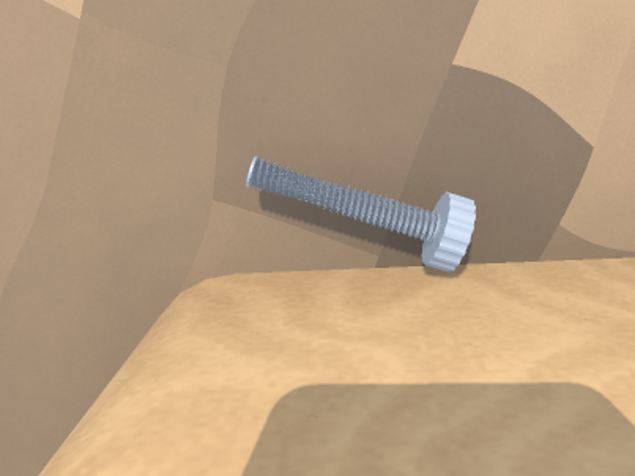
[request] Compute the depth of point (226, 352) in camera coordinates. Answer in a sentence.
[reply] It's 10.8 centimetres away.
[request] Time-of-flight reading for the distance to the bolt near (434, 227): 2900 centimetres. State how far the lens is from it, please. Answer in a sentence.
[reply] Roughly 13.2 centimetres. The 2900 centimetres figure must have the wrong number or unit.
